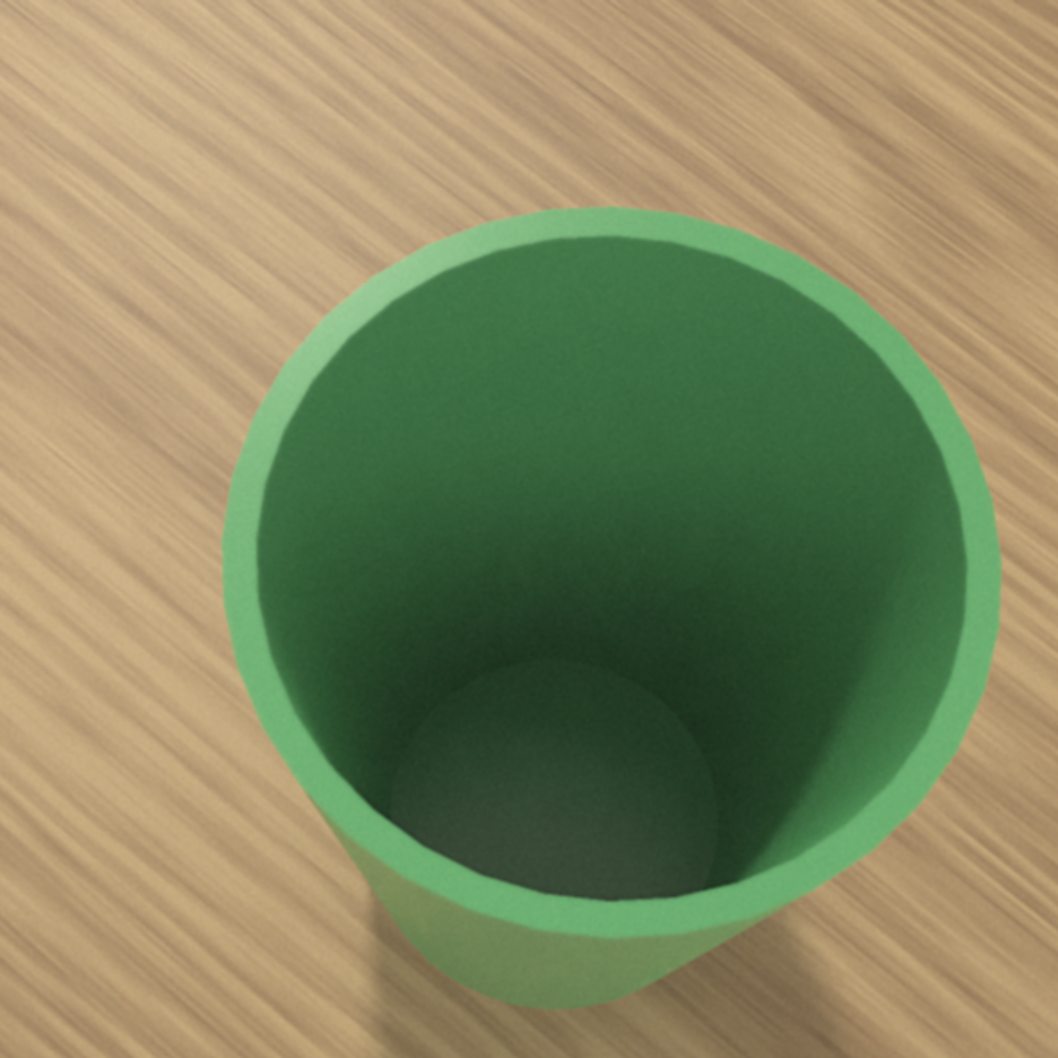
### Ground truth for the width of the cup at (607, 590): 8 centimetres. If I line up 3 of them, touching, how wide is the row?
24 centimetres.

